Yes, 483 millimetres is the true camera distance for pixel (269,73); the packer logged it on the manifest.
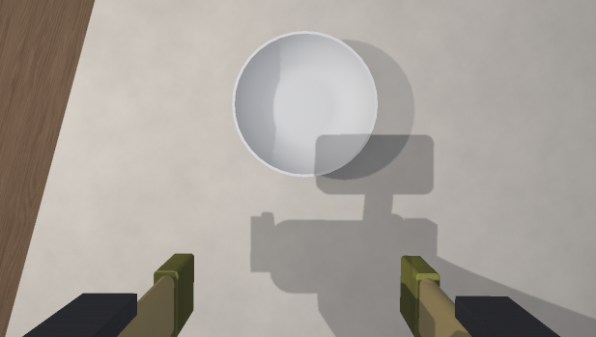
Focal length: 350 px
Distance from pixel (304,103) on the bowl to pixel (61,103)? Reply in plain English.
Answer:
It comes to 1245 millimetres.
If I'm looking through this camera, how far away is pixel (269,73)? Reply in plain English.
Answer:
It's 483 millimetres.
